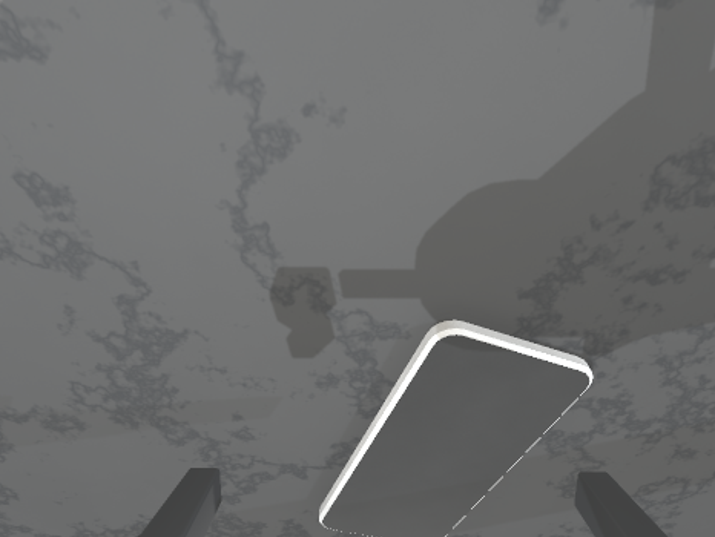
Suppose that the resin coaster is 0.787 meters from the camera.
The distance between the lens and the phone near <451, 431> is 0.21 meters.
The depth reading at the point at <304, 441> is 0.226 meters.
